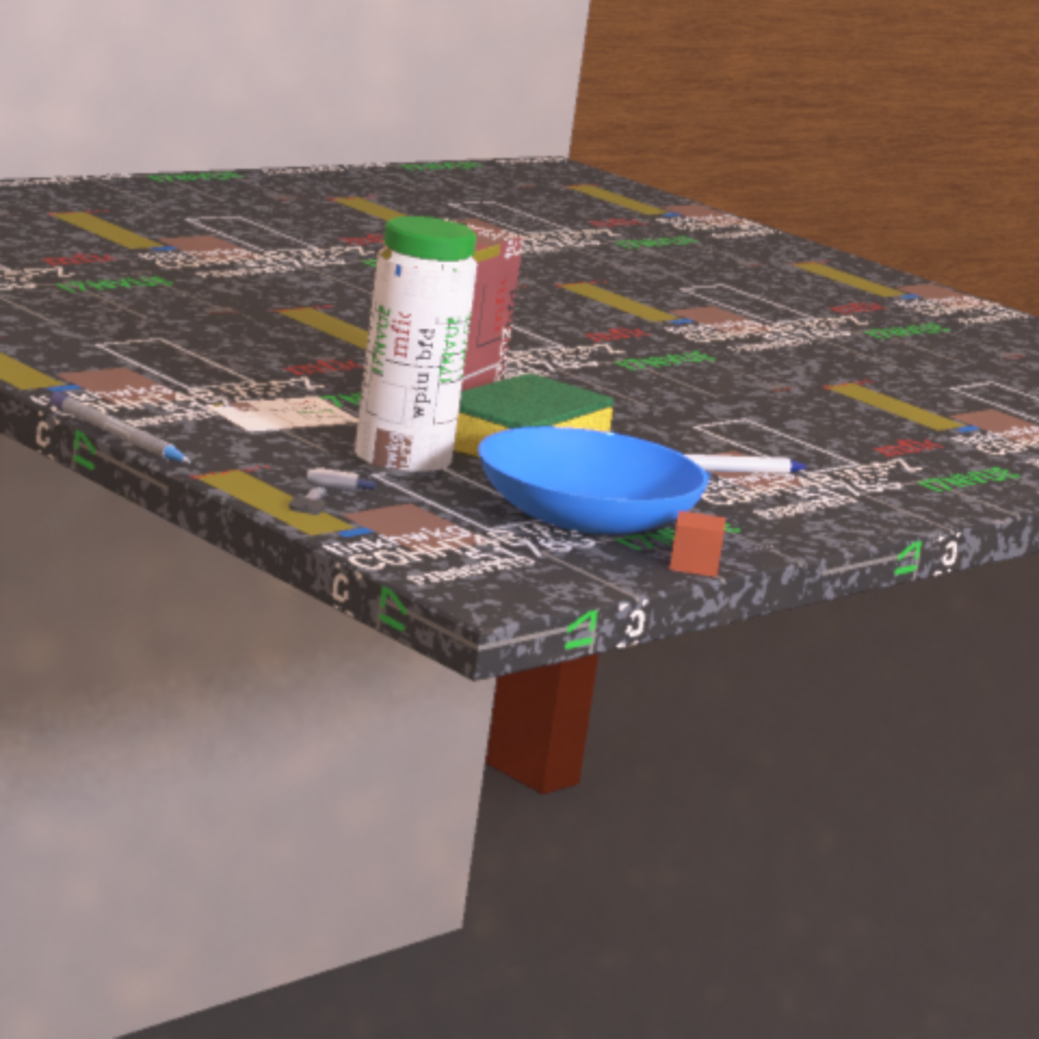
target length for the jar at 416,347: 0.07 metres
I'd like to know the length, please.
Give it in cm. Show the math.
Depth ≈ 167.2 cm
Opposite edges: (400, 475), (432, 220)
Size in pixels = sqrt((432 - 400)^2 + (475 - 220)^2) = 257 px
Focal length ≈ 2730 px
Real size = depth * size in pixels / focal length = 167.2 * 257 / 2730 = 15.7 cm
